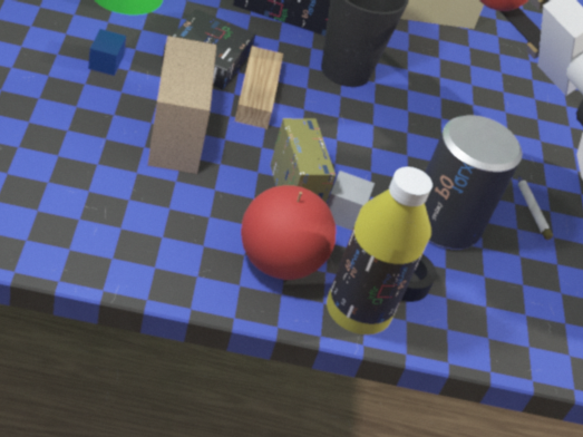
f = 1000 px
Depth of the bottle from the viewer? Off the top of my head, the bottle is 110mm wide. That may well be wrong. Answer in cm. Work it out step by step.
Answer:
True span ≈ 5.7 cm
Edges: (350, 237), (417, 263)
Apparent span = sqrt((417 - 350)^2 + (263 - 237)^2) = 72 px
Distance from the camera = focal length * true span / apparent span = 1000 * 5.7 / 72 = 79.2 cm
